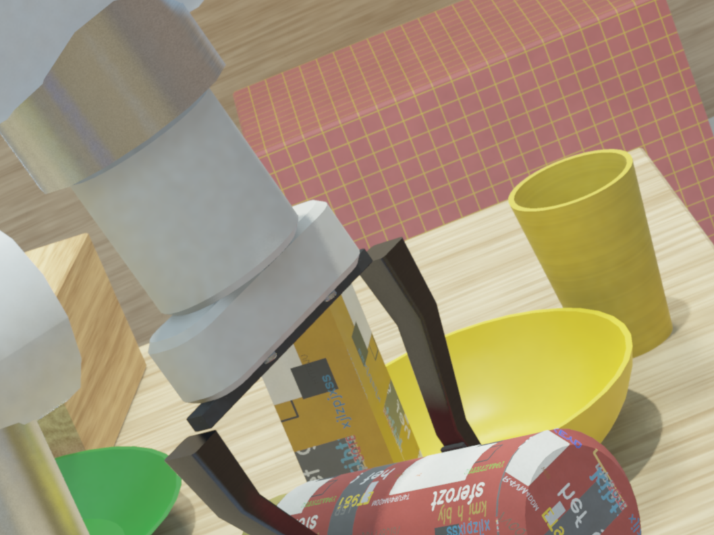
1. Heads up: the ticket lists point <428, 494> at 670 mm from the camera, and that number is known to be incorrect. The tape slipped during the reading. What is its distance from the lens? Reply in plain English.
Point <428, 494> sits 882 mm from the camera.
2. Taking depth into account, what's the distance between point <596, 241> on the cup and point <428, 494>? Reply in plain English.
From point <596, 241> on the cup to point <428, 494> it is 503 mm.
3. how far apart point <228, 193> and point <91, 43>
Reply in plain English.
Taking depth into account, point <228, 193> and point <91, 43> are 66 mm apart.
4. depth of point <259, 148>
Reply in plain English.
Measured from the camera, point <259, 148> is 3697 mm away.
